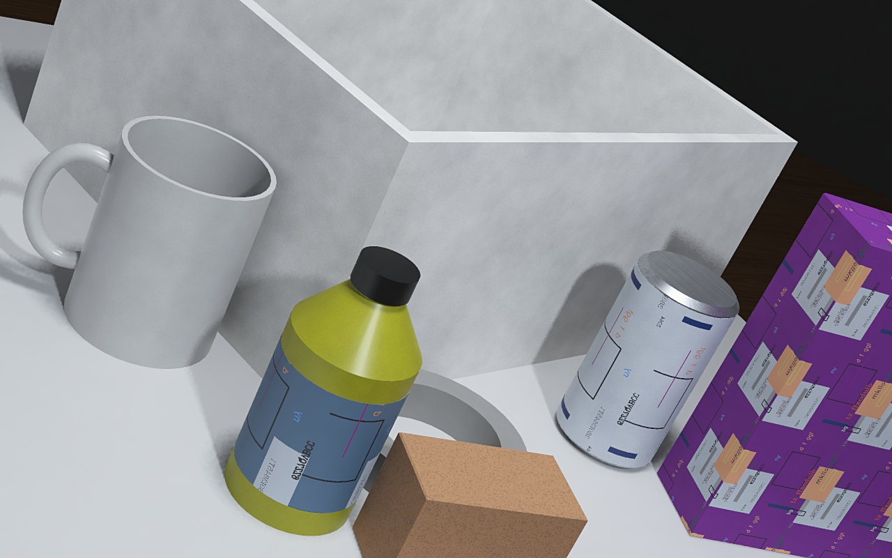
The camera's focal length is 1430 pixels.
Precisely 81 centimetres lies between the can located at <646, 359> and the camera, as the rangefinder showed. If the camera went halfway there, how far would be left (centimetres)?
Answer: That would be 40.5 centimetres.
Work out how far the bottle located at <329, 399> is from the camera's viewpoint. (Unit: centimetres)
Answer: It's 63.9 centimetres away.
